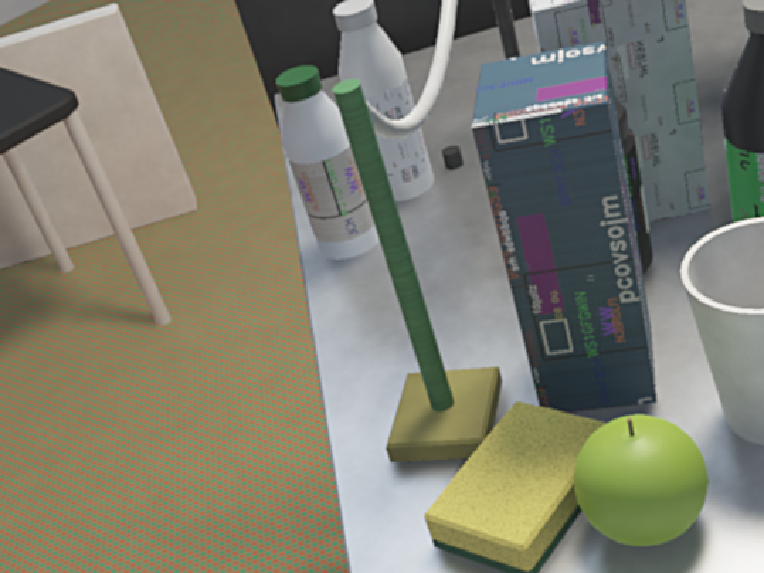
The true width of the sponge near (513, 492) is 0.066 m.
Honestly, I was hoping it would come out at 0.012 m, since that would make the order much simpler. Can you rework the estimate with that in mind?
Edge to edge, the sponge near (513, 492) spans 0.066 m.
